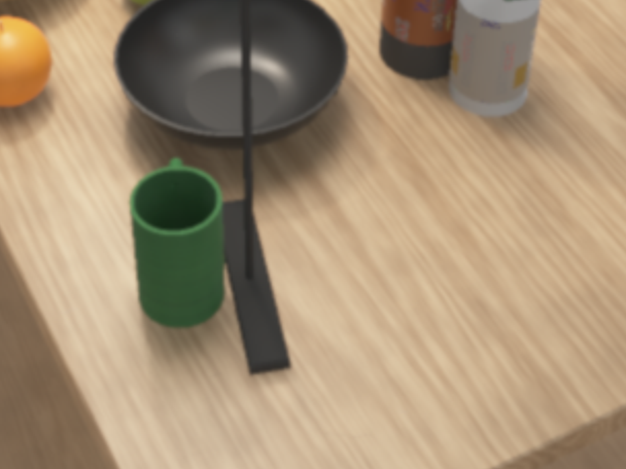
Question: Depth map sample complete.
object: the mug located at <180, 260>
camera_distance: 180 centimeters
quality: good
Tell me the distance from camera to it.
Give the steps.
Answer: Distance from the camera ≈ 180.0 cm (given)
So the depth is 180.0 cm.
